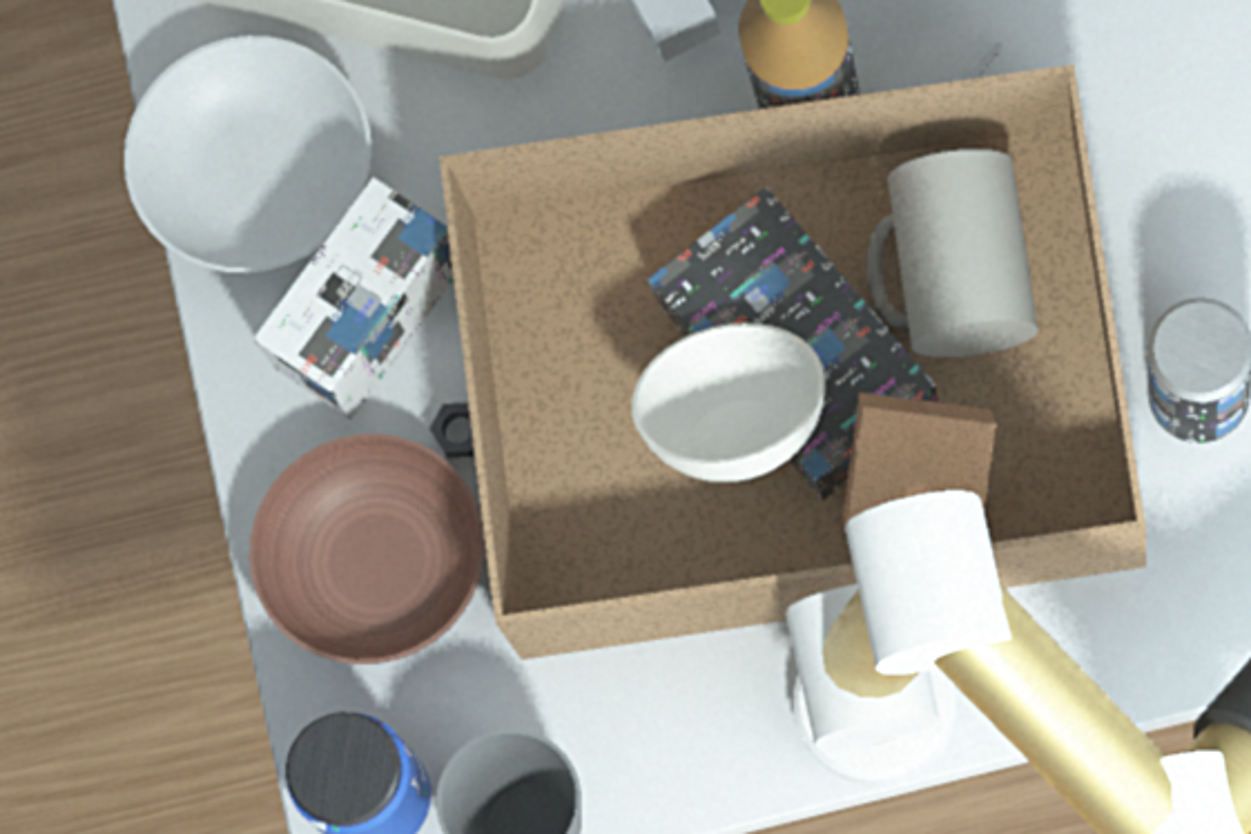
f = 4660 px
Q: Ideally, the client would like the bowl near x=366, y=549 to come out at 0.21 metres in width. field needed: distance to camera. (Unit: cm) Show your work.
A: Real size ≈ 14.5 cm
Opposite edges: (250, 548), (482, 548)
Size in the image = 482 - 250 = 232 px
Distance = focal length · real size / size in the image = 4660 · 14.5 / 232 = 291.2 cm
